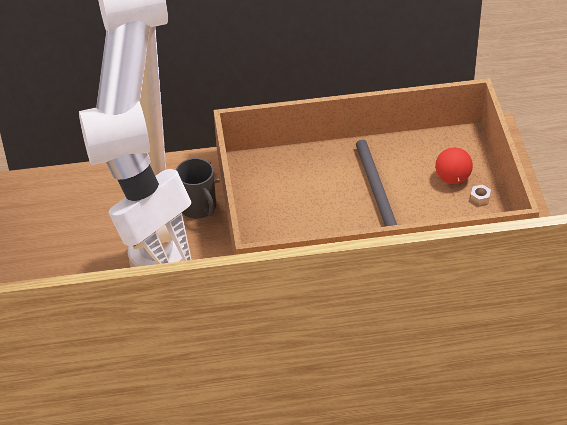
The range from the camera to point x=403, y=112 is 3.04 metres.
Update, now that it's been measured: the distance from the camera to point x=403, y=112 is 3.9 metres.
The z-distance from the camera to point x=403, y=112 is 3.9 metres.
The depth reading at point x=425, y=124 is 3.95 metres.
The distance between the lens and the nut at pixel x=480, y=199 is 3.73 metres.
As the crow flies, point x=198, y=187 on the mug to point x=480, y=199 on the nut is 0.75 metres.
